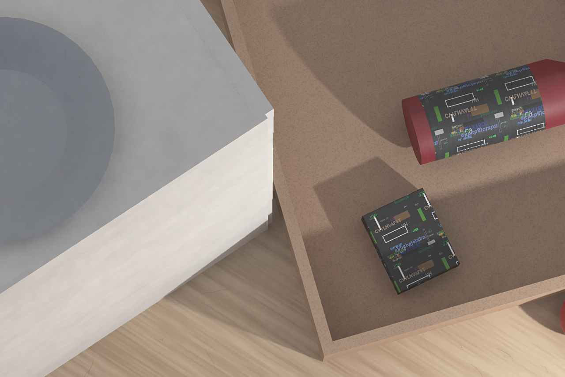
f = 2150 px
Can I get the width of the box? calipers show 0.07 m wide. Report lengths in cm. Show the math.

Physical size = 7.0 cm, as given
There's nothing to calculate: the width is 7.0 cm.
